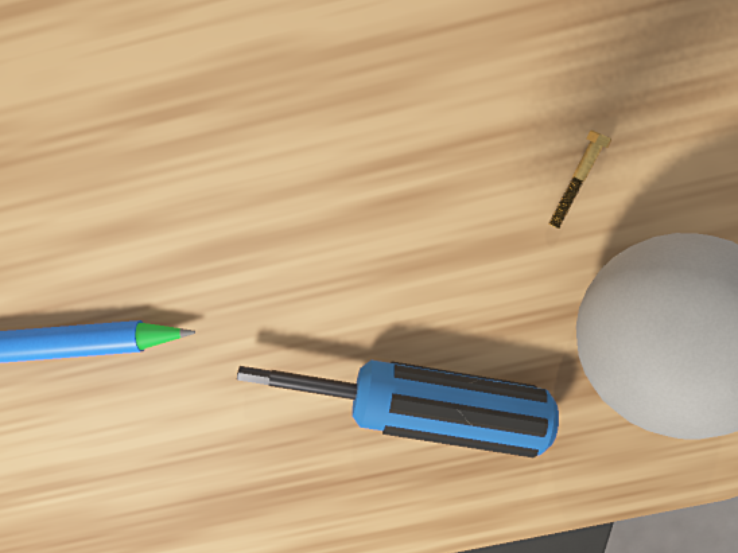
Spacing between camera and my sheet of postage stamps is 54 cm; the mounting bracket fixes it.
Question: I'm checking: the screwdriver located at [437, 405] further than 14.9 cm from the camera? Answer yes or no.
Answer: Yes

